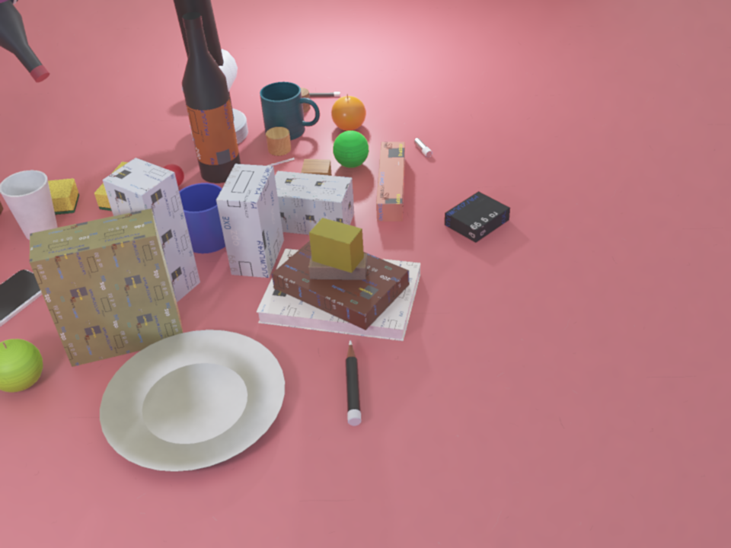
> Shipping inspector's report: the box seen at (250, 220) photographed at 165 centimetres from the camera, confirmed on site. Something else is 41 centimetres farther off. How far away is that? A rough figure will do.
That comes to 206 centimetres.
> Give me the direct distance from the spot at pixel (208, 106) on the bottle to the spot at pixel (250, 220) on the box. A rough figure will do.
It comes to 38 centimetres.
